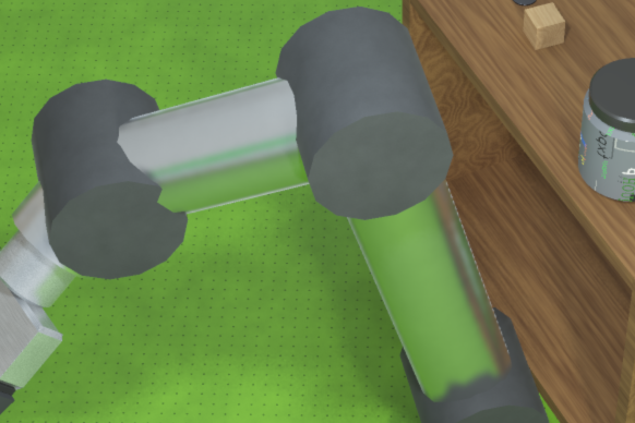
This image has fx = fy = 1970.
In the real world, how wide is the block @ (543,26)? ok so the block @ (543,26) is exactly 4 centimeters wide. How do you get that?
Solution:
True span ≈ 4.0 cm (as stated)
Answer: 4.0 cm
